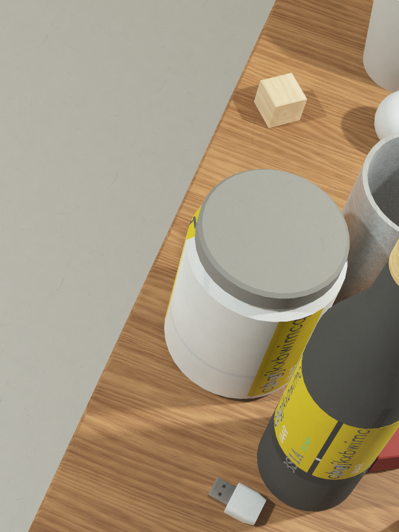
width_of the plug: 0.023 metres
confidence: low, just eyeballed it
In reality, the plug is 0.018 metres wide.
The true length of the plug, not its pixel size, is 0.03 metres.
